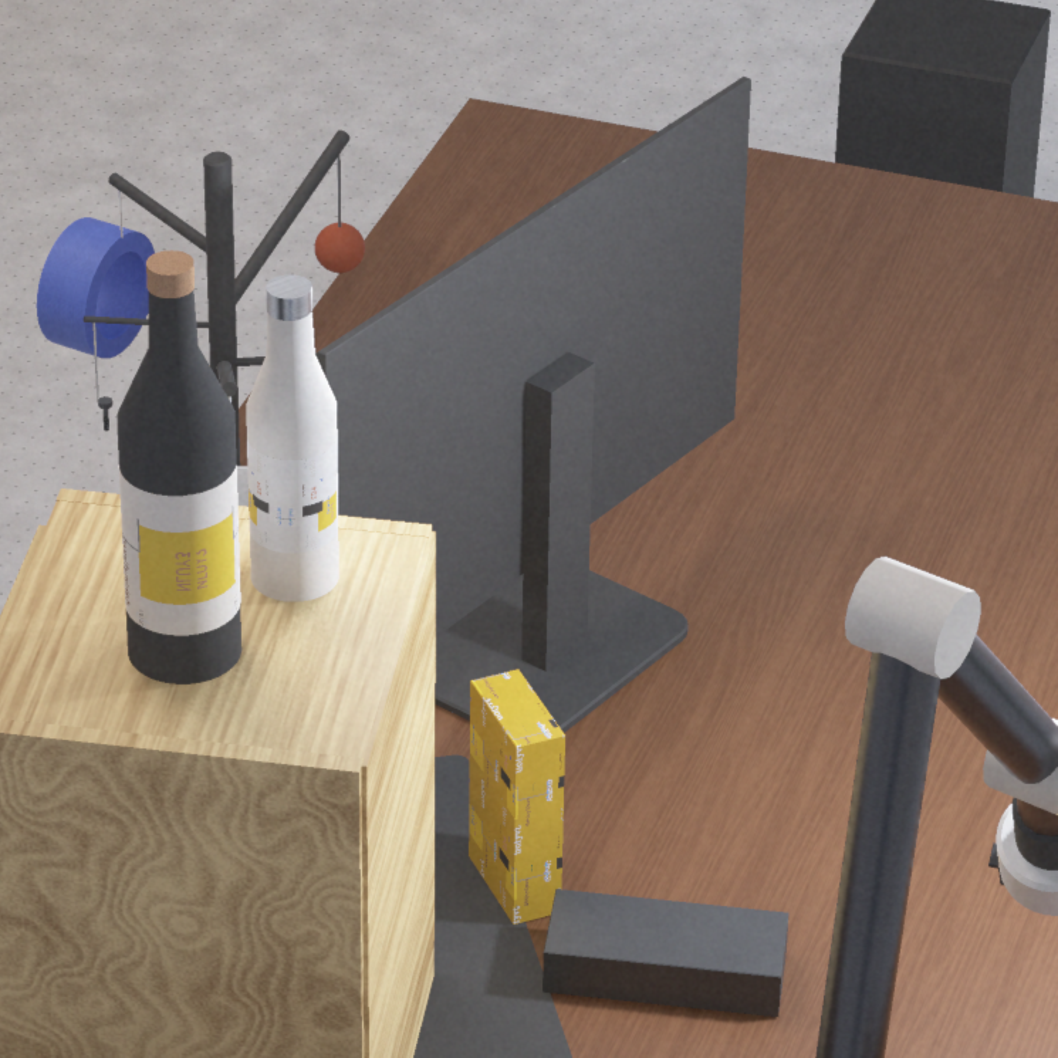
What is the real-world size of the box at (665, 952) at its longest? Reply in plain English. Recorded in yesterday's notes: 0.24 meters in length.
0.24 meters end to end.
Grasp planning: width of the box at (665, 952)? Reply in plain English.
0.11 meters
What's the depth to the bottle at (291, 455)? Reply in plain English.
3.85 meters from the camera.
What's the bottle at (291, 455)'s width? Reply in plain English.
0.08 meters
